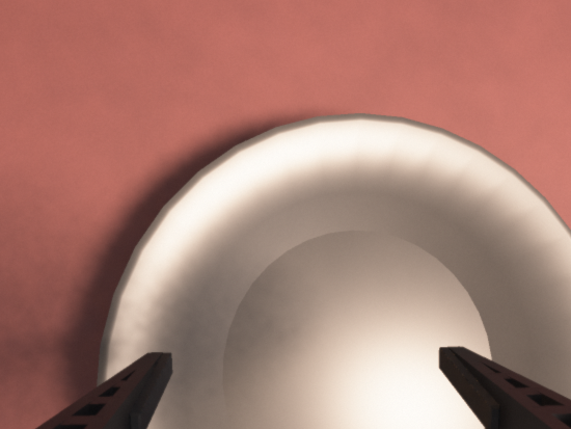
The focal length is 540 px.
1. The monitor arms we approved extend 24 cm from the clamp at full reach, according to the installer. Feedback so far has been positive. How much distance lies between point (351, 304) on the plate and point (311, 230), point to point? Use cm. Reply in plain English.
Approximately 3.3 cm.
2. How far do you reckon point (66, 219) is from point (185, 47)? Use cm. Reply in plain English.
Somewhere around 8.3 cm.
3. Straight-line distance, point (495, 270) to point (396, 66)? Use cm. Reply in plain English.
Straight line: 9.7 cm.
